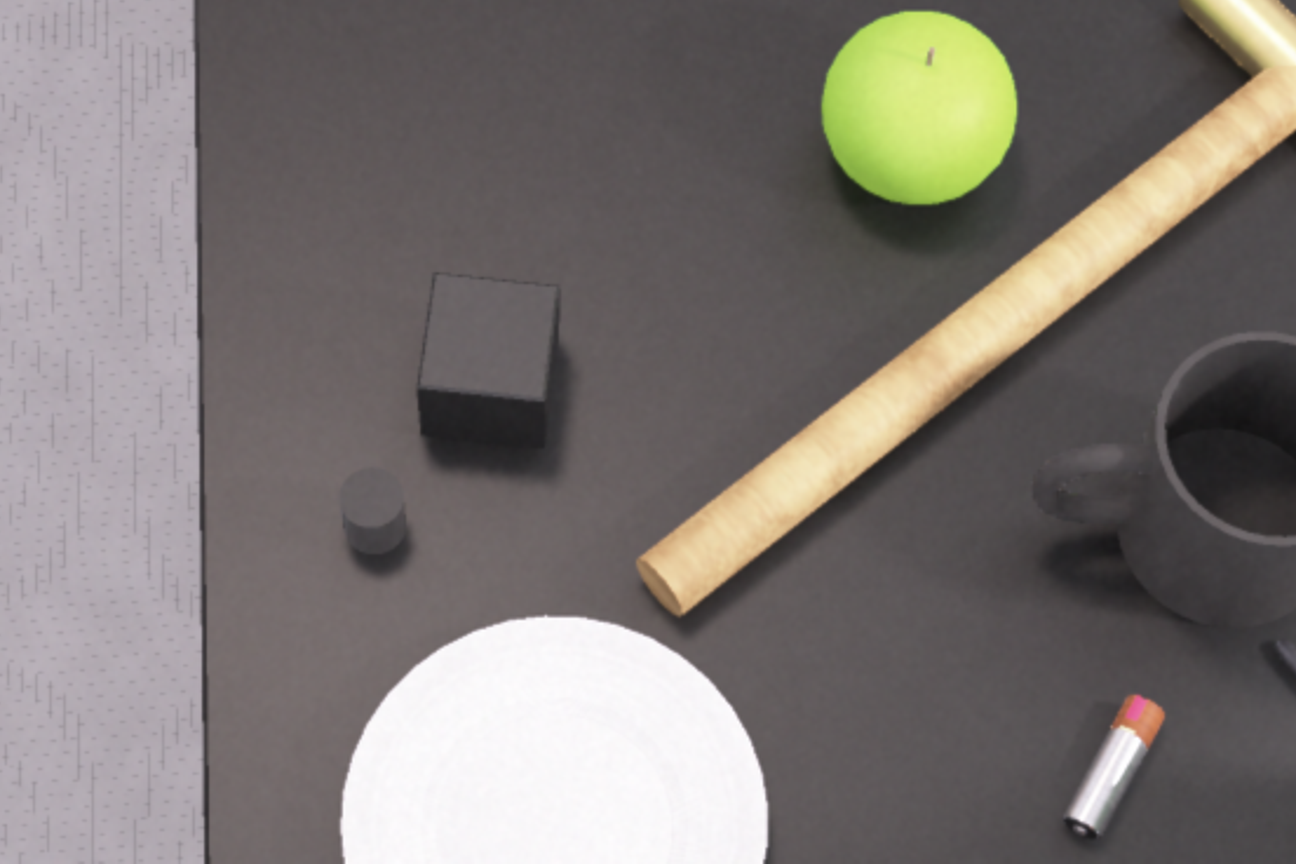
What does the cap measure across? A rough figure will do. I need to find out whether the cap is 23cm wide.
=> 2cm.
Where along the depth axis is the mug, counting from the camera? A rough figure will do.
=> 114cm.
